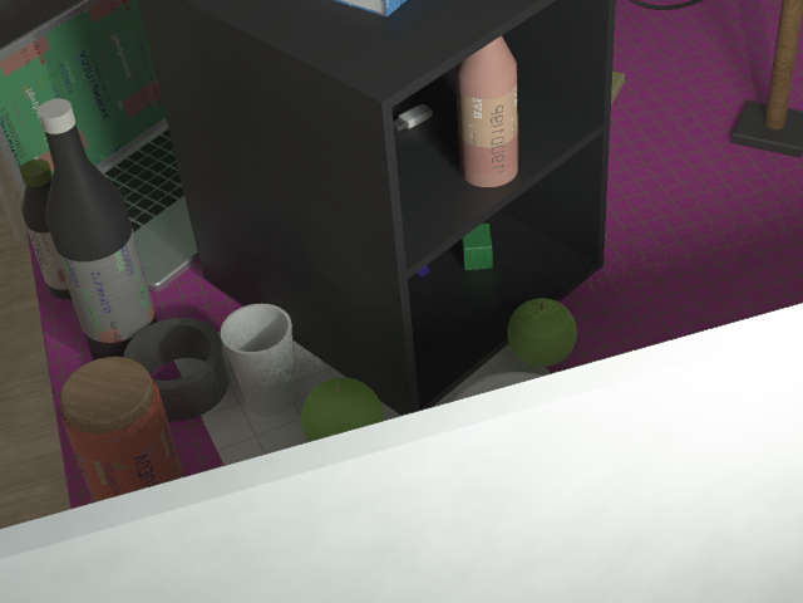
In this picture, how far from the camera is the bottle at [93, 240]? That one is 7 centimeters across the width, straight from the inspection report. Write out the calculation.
Physical size ≈ 7.0 cm, as given
Endpoints: (53, 239), (127, 214)
Size in pixels = √((127 - 53)² + (239 - 214)²) = 78 px
Focal length ≈ 1330 px
Depth = focal length × physical size / size in pixels = 1330 × 7.0 / 78 = 119.4 cm
